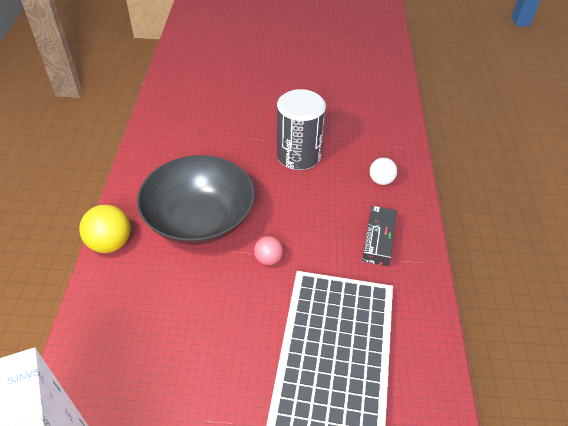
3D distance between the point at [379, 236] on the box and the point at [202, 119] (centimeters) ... 39
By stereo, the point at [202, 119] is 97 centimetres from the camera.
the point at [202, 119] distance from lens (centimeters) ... 97
